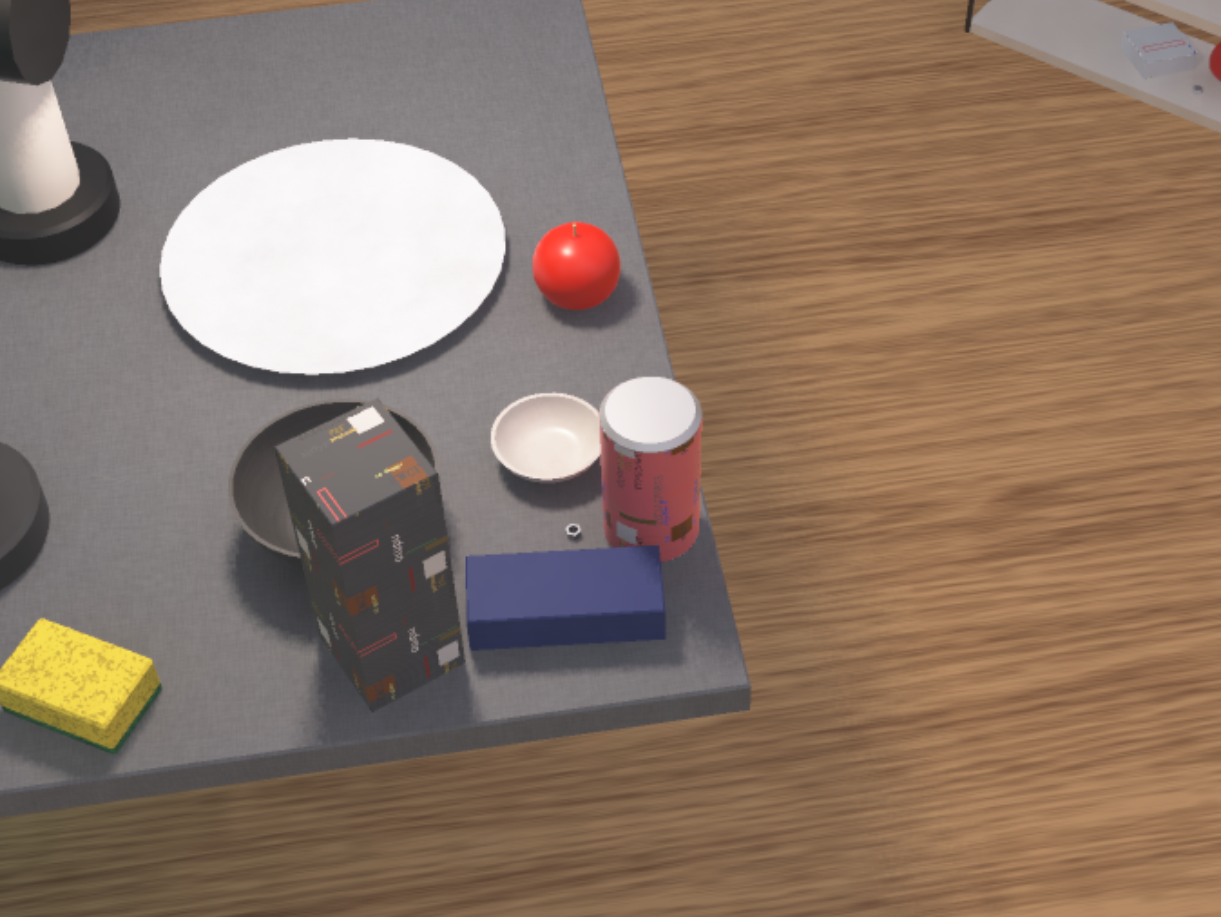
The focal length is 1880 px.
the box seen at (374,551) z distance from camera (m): 1.099
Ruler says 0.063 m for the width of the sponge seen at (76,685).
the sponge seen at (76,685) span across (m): 0.063
